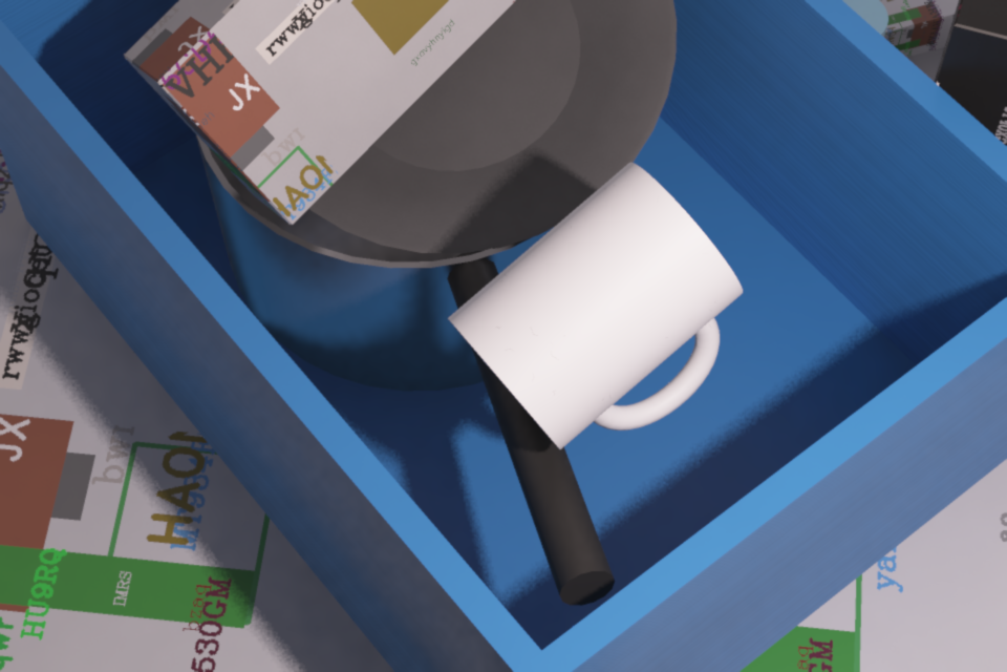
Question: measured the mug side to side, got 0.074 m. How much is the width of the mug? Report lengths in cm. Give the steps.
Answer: Real span ≈ 7.4 cm (as stated)
No estimate is needed, so the answer is 7.4 cm.
